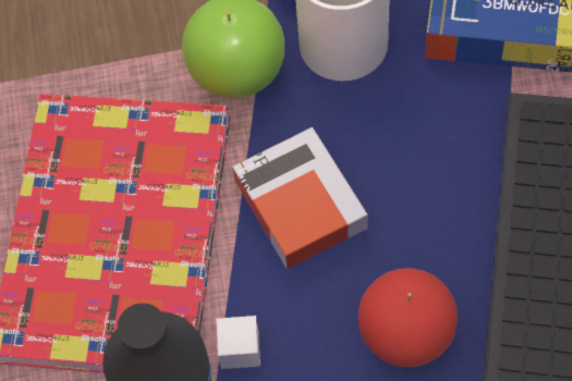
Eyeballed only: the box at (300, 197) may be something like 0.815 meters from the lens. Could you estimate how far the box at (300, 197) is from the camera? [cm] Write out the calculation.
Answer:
Physical span ≈ 7.3 cm
Endpoints: (259, 220), (340, 173)
Span in pixels = √((340 − 259)² + (220 − 173)²) = 94 px
Focal length ≈ 1400 px
Depth = focal length × physical span / span in pixels = 1400 × 7.3 / 94 = 108.7 cm
